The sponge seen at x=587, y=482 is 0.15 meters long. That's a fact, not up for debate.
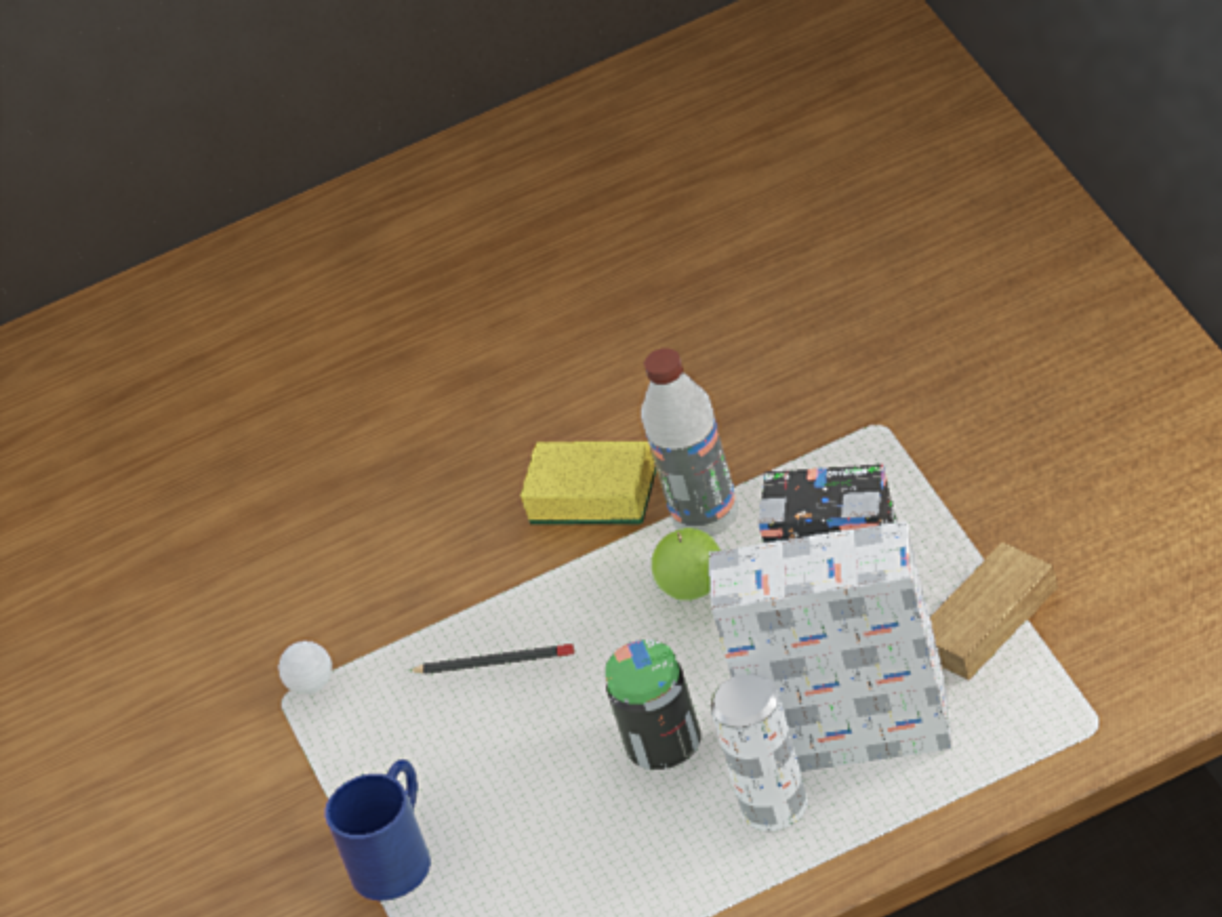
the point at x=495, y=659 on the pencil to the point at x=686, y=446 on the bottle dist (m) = 0.33
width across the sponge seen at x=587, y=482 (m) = 0.1
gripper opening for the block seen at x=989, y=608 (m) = 0.08
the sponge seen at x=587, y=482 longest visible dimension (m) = 0.15
